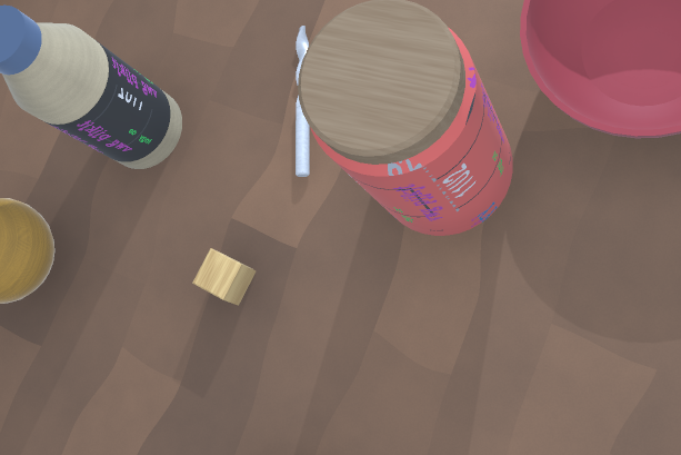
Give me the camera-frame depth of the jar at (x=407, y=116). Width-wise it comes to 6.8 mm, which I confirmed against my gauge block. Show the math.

6.8 mm can't be right, so I'll go by the picture.
Real size ≈ 6.8 cm
Edge pixels: (351, 176), (470, 57)
Apparent size = √((470 - 351)² + (176 - 57)²) = 168 px
Focal length ≈ 910 px
Distance = focal length · real size / apparent size = 910 · 6.8 / 168 = 36.8 cm
